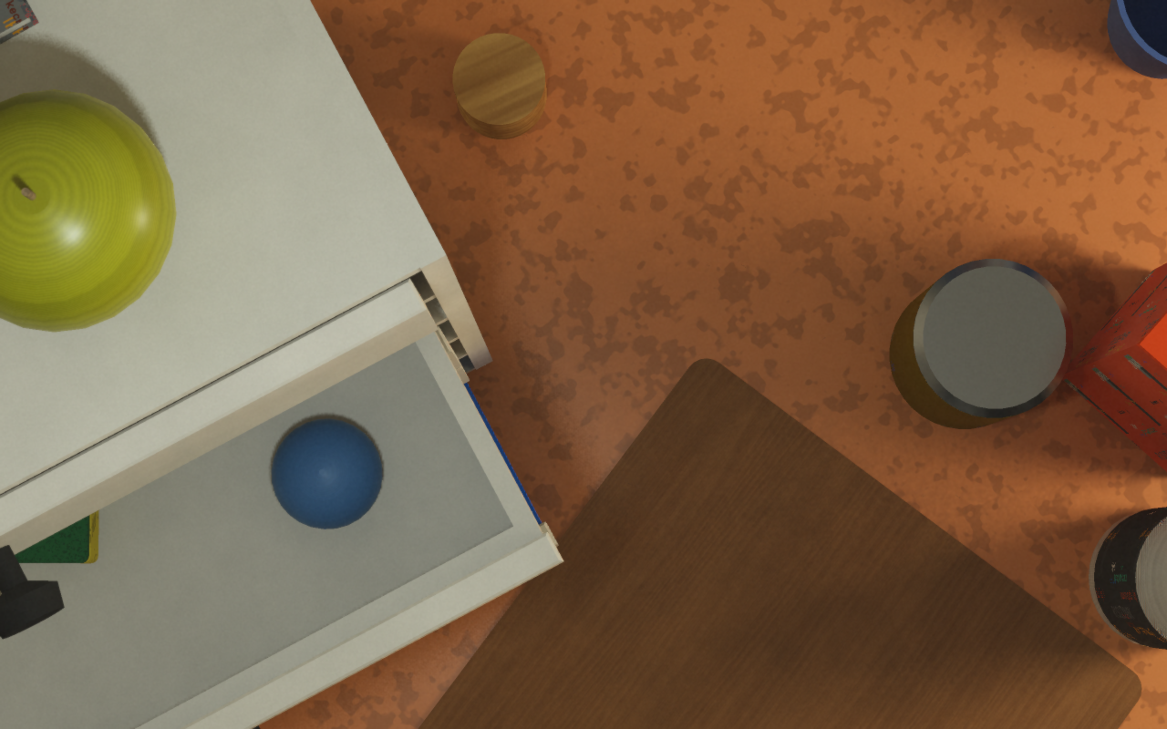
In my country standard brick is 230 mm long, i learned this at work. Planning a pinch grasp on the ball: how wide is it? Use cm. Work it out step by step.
Depth: about 106.6 cm
Opposite edges: (287, 512), (365, 434)
Size in the image = sqrt((365 - 287)^2 + (512 - 434)^2) = 110 px
Focal length: about 2790 px
Physical size = depth * size in the image / focal length = 106.6 * 110 / 2790 = 4.2 cm
